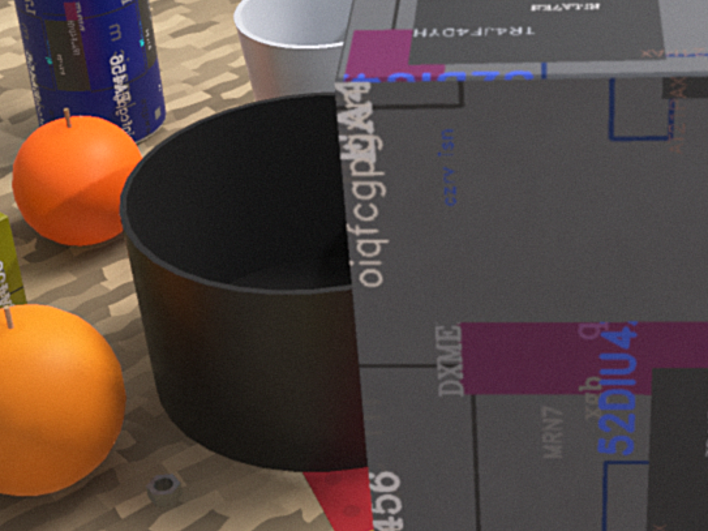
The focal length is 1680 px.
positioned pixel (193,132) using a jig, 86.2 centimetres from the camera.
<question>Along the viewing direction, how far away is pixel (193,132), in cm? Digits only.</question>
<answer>86.2</answer>
